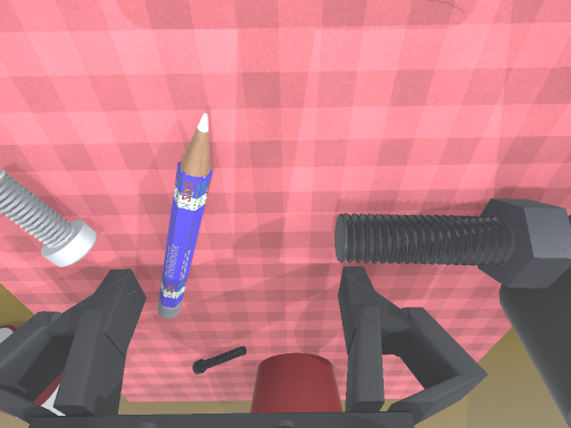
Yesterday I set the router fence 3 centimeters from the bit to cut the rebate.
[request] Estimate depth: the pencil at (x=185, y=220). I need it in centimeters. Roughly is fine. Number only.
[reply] 10
